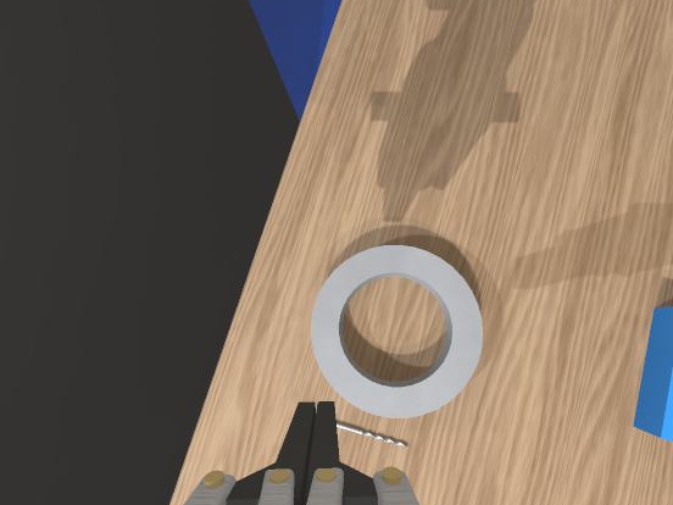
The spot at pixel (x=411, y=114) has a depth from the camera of 31 centimetres.
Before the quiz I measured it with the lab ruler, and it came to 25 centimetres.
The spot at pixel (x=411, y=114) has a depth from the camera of 25 centimetres.
